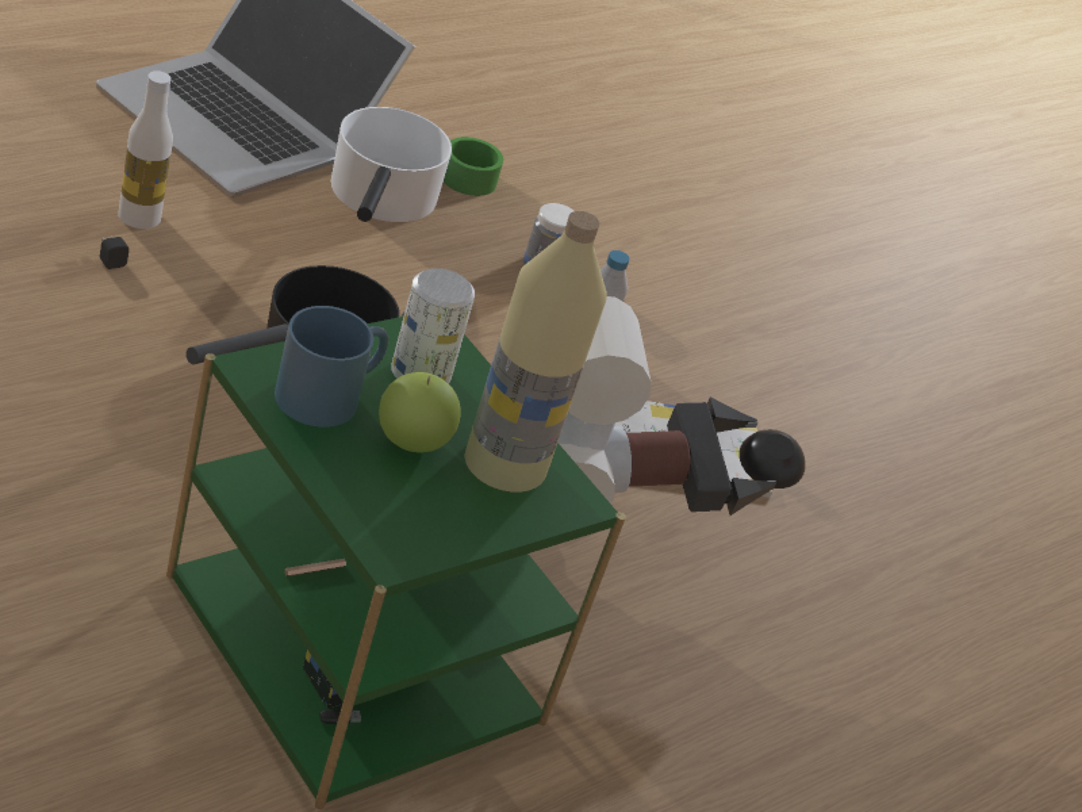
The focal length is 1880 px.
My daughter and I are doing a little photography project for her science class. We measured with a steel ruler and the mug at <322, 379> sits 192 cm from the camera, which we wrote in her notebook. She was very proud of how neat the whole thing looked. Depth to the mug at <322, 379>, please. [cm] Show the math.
Depth = 192.0 cm, as given
Answer: 192.0 cm
